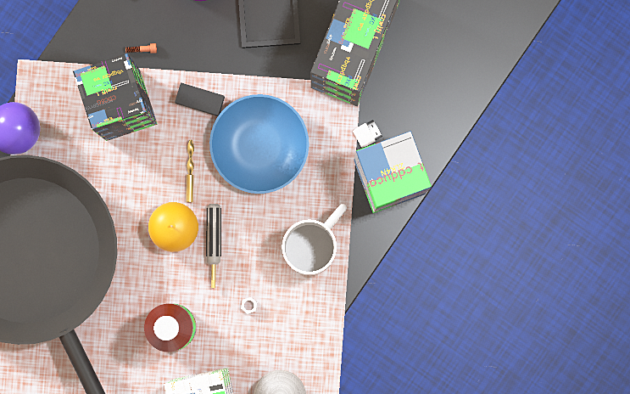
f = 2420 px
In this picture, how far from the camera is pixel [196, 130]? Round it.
3.1 m
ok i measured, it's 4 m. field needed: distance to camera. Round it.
4 m
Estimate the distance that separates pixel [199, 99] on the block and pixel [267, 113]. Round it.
0.1 m
